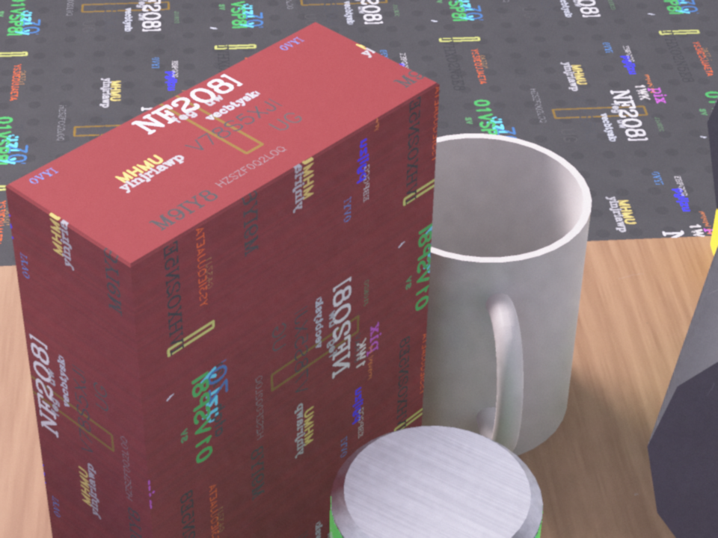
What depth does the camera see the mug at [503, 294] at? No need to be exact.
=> About 27 inches from the camera.
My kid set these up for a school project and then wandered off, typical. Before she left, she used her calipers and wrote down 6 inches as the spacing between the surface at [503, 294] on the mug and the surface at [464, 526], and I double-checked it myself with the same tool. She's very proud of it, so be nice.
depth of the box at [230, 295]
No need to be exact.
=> 22 inches.
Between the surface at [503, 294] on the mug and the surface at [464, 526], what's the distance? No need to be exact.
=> I get 6 inches.
